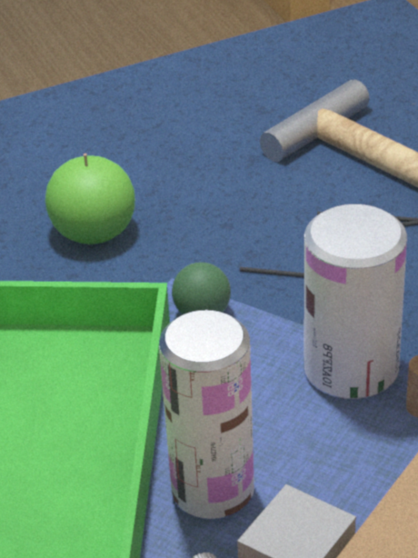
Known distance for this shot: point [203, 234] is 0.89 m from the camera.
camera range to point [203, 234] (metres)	0.89
